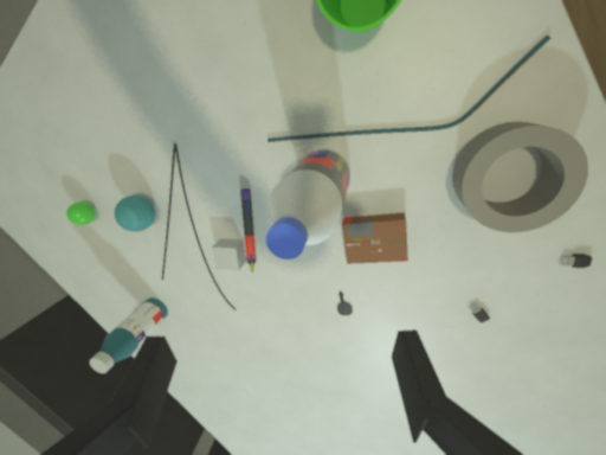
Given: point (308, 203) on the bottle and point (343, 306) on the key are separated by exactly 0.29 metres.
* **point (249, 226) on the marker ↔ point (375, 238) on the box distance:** 0.186 metres
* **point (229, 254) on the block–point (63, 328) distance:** 1.182 metres
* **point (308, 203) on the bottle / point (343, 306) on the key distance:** 0.29 metres
